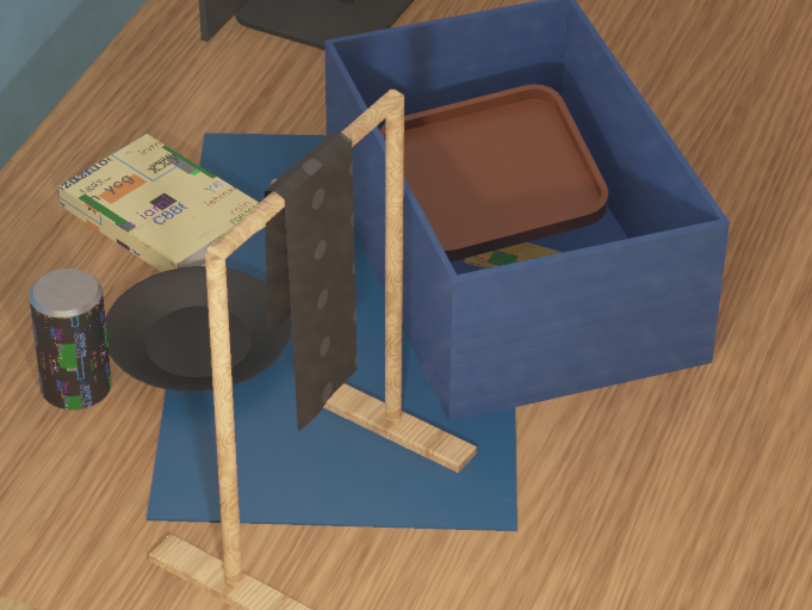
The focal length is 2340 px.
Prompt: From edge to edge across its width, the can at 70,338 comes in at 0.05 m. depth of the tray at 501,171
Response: 1.74 m

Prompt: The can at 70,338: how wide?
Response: 0.05 m

